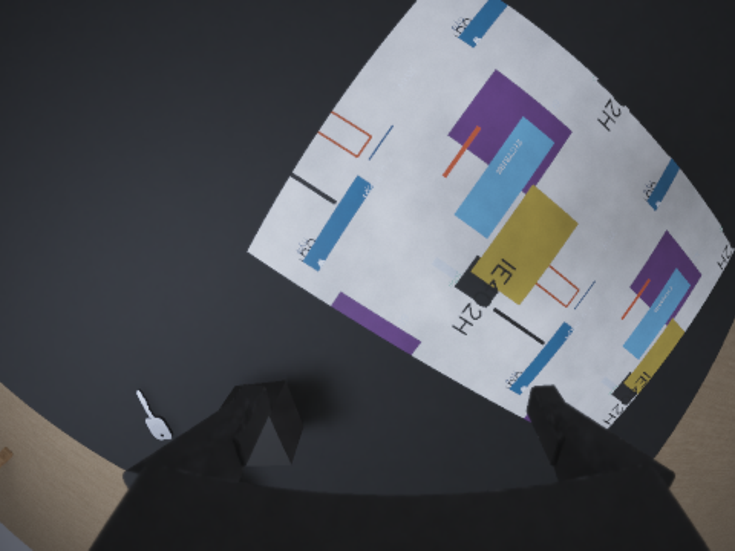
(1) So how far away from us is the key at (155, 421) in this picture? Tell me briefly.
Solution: 25.2cm or so.
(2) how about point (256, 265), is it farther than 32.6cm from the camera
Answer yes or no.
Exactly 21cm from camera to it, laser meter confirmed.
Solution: no
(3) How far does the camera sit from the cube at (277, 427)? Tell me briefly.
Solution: Depth: 19.9cm.
